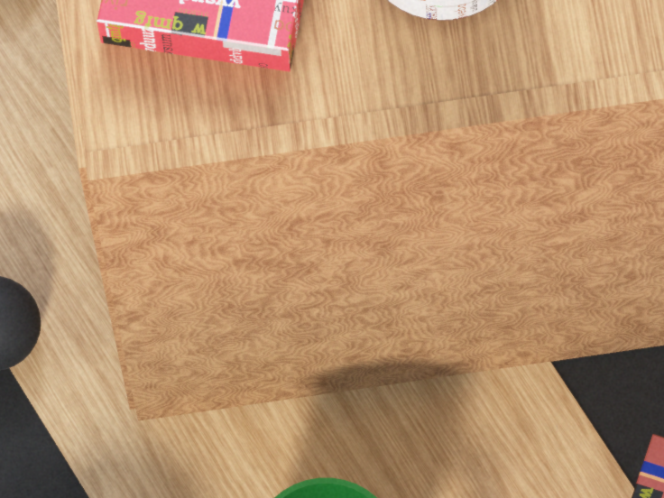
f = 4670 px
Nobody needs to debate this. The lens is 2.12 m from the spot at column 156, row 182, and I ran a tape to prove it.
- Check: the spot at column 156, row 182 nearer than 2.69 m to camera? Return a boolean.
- true
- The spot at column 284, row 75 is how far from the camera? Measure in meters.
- That's 2.12 m.
